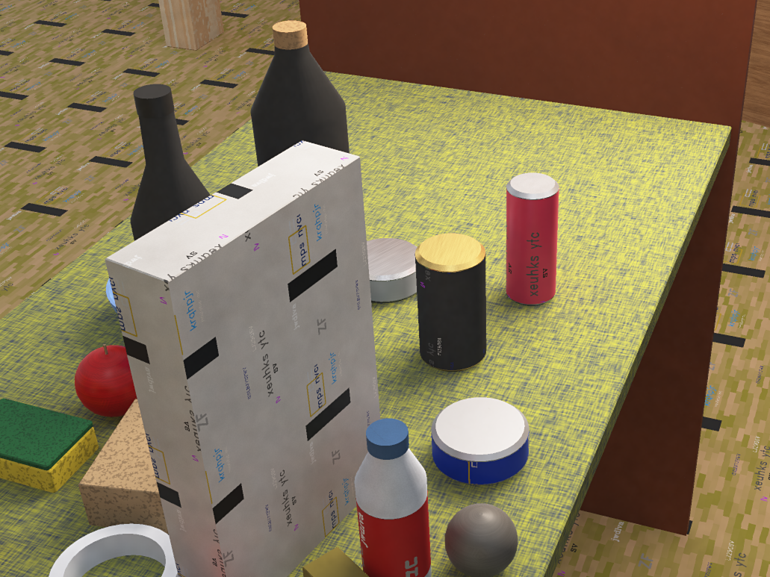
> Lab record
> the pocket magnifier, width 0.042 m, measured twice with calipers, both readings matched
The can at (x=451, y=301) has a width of 0.064 m.
